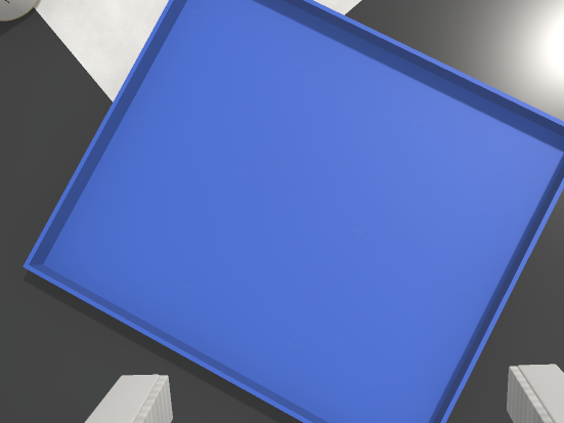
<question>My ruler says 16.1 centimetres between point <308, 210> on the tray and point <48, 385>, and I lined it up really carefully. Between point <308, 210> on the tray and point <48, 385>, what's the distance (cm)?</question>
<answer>No need to estimate: it's 16.1 centimetres.</answer>
